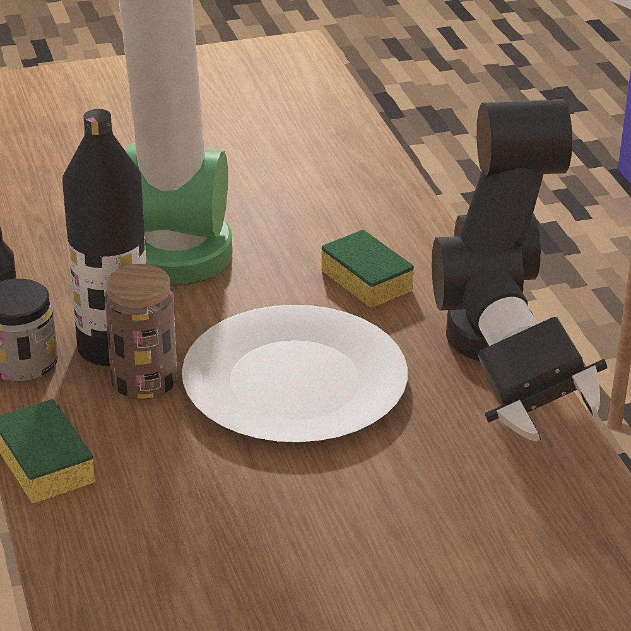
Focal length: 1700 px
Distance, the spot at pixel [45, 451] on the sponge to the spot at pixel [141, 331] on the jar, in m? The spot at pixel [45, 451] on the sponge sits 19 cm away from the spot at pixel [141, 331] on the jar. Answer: 0.19
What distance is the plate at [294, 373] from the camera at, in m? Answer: 2.15
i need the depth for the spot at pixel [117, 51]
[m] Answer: 4.98
